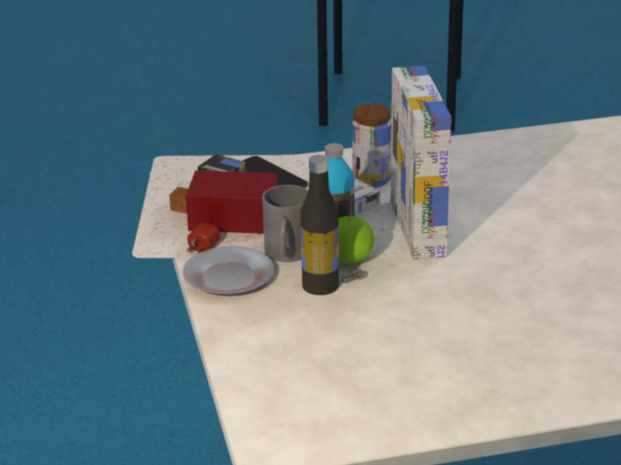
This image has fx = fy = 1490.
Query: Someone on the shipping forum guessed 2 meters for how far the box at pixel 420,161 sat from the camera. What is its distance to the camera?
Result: Depth: 2.38 meters.
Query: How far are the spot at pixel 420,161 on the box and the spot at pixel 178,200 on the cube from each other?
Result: Somewhere around 0.47 meters.
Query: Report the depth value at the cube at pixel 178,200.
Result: 2.61 meters, roughly.
